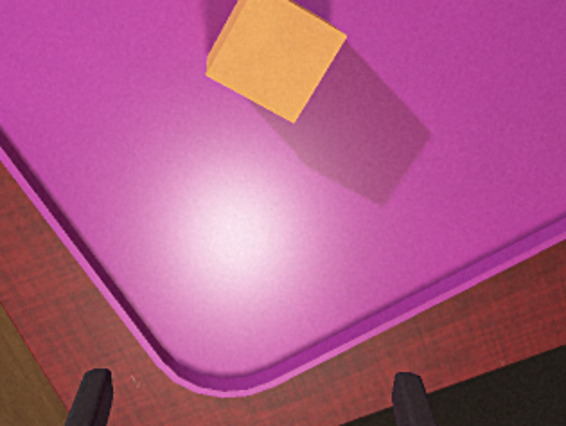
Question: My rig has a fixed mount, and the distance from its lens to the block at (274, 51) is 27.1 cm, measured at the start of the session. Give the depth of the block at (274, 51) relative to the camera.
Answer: 27.1 cm

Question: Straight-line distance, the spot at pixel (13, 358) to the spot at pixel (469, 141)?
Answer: around 156.1 cm

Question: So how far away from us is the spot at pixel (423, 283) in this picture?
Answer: around 38.1 cm

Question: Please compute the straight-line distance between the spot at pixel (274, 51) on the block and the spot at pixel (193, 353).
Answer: around 19.8 cm

